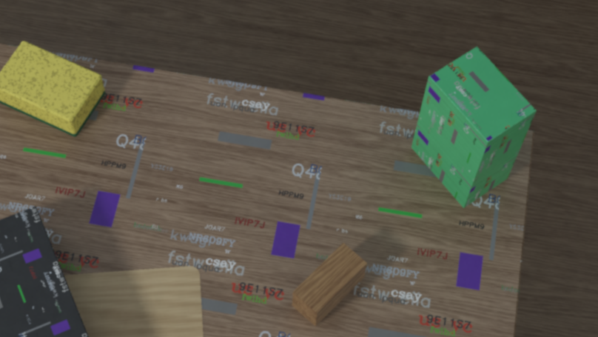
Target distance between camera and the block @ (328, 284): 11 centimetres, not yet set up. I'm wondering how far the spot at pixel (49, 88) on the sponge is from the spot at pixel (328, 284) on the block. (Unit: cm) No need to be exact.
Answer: The segment joining the spot at pixel (328, 284) on the block and the spot at pixel (49, 88) on the sponge has a length of 40 centimetres.
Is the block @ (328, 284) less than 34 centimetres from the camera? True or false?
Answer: false
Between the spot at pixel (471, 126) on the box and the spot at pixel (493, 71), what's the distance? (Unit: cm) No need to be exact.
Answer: A straight line from the spot at pixel (471, 126) on the box to the spot at pixel (493, 71) would be 7 centimetres long.
